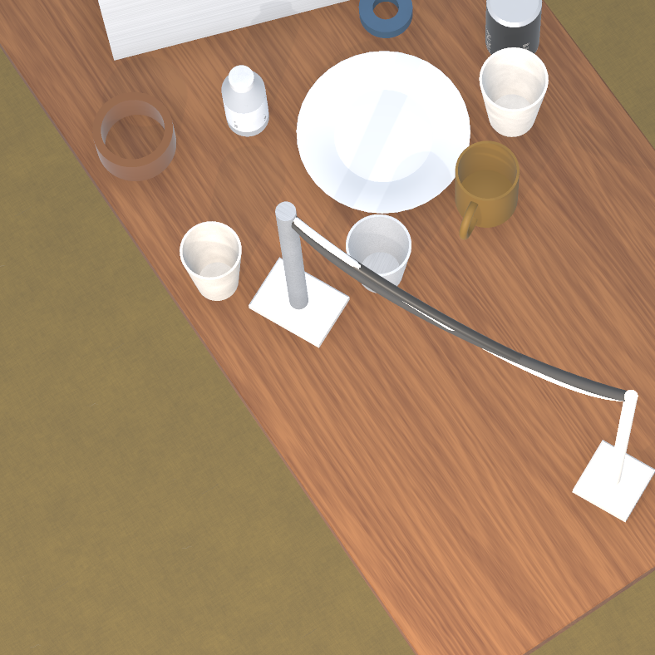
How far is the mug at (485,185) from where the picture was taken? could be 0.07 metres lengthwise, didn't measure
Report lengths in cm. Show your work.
Actual size ≈ 10.4 cm
Edge pixels: (487, 140), (487, 227)
Size in pixels = 227 - 140 = 87 px
Focal length ≈ 3070 px
Distance from the camera = focal length * actual size / size in pixels = 3070 * 10.4 / 87 = 367.0 cm
